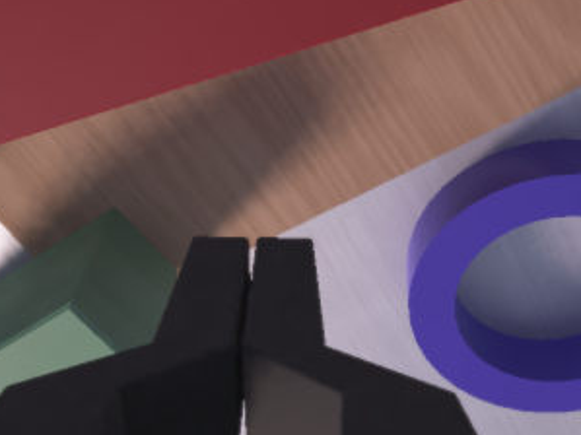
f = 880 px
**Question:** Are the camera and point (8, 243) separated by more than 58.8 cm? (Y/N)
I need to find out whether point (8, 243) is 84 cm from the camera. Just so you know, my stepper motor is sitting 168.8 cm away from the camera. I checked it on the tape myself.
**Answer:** N

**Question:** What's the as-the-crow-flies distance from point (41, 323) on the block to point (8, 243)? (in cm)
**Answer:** approx 7.1 cm

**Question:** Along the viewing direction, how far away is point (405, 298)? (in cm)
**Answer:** Close to 35 cm.

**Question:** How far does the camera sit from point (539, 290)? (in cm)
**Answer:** Depth: 34.3 cm.

